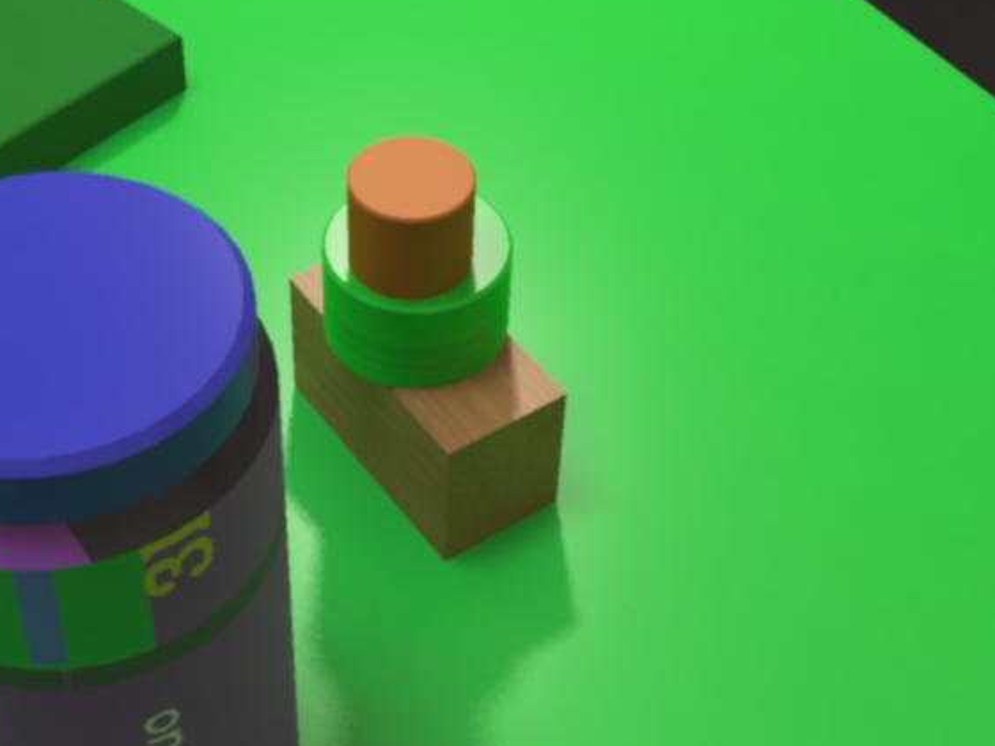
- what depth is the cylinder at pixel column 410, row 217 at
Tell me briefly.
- Maybe 40.5 centimeters.
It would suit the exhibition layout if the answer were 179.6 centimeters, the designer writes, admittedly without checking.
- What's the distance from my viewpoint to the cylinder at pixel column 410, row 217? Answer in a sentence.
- The camera is 40.5 centimeters from the cylinder at pixel column 410, row 217.
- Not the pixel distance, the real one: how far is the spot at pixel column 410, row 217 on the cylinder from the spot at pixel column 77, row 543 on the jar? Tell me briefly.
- 13 centimeters
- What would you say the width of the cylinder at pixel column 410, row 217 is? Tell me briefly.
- The cylinder at pixel column 410, row 217: about 2.6 centimeters.
